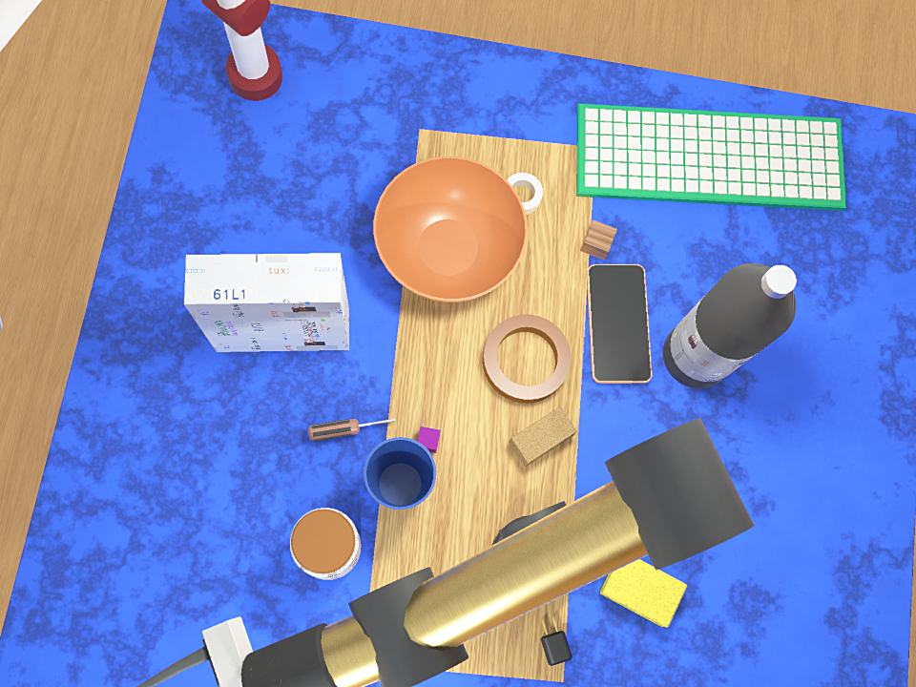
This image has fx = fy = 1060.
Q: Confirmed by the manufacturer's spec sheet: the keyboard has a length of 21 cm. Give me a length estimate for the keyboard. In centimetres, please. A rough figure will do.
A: 21 cm
